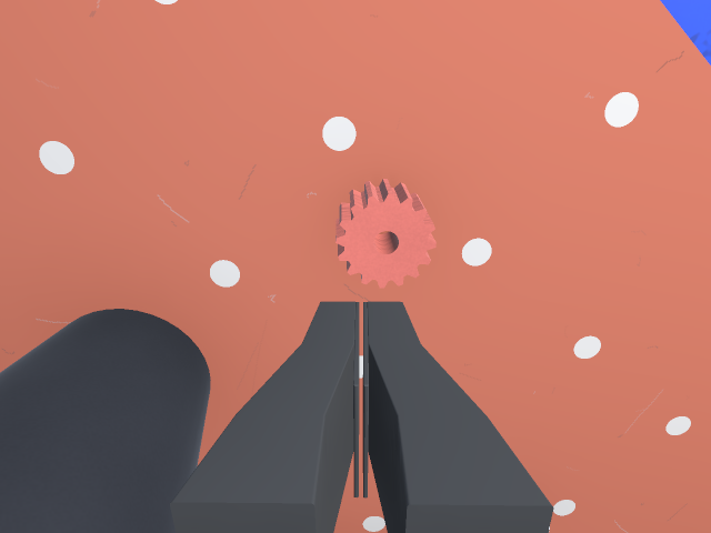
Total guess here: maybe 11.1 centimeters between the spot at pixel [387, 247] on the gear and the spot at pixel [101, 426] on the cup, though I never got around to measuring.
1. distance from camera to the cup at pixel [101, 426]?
Roughly 11 centimeters.
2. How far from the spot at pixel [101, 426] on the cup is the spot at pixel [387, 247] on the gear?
Roughly 8.7 centimeters.
